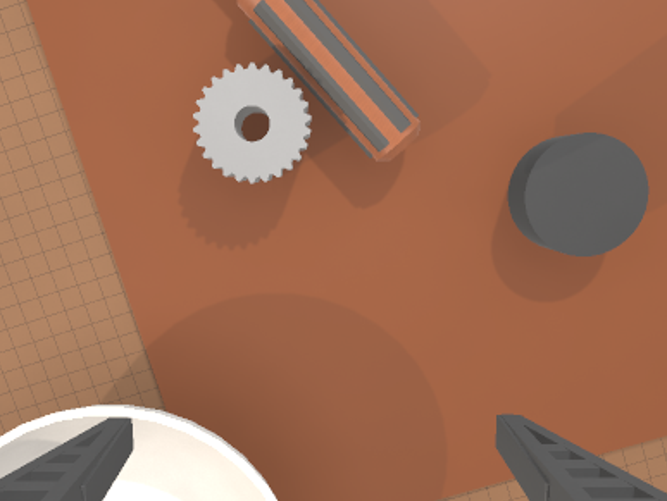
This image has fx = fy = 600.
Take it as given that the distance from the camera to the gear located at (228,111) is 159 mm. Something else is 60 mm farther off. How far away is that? 219 mm
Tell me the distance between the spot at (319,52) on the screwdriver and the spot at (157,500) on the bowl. Approx. 145 mm
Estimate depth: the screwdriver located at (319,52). Approx. 160 mm
